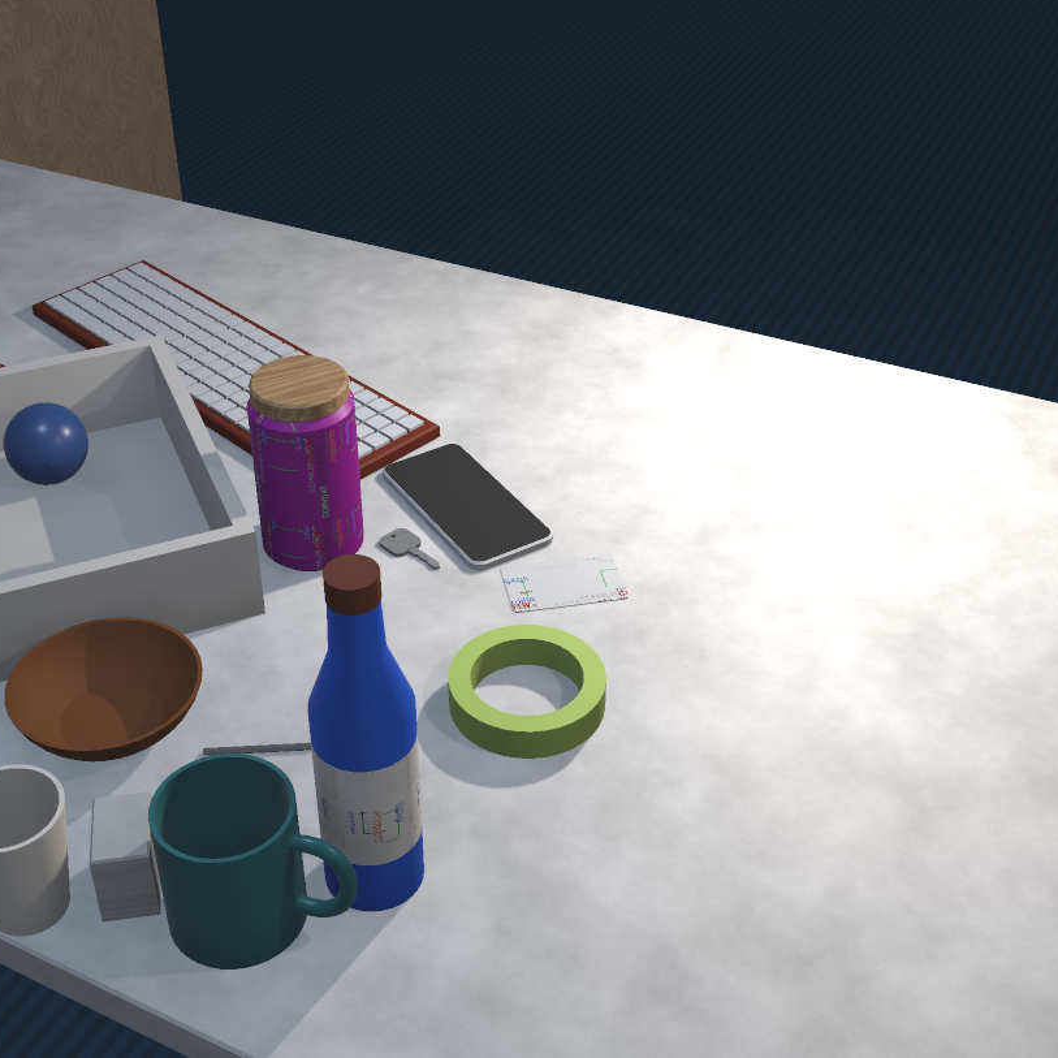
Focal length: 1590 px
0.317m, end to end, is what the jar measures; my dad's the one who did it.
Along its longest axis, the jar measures 0.317m.
